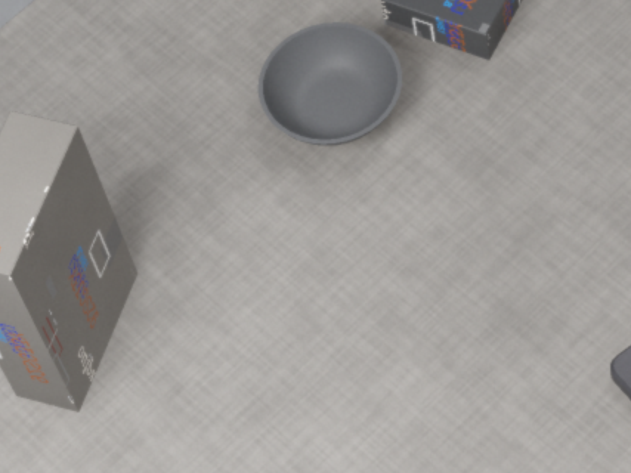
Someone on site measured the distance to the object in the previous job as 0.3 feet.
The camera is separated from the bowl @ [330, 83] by 4.8 feet.
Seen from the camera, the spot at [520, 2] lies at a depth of 4.9 feet.
